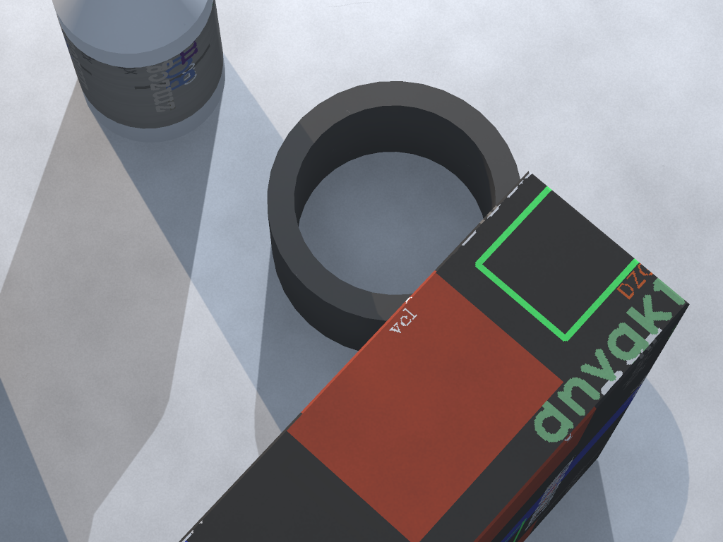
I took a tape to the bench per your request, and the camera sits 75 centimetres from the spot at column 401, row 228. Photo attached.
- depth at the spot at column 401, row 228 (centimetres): 75
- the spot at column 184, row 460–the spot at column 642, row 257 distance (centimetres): 20
